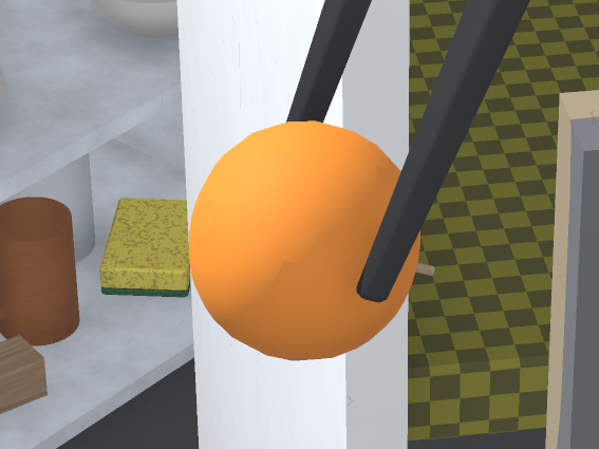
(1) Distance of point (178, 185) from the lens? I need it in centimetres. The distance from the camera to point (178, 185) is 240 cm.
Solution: 240
